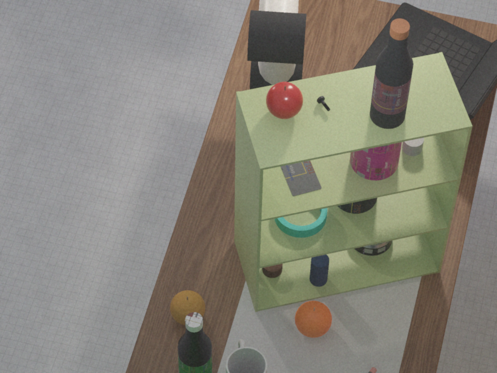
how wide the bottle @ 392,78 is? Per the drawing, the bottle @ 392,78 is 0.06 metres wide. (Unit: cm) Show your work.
Real span ≈ 6.0 cm (from the question)
Answer: 6.0 cm
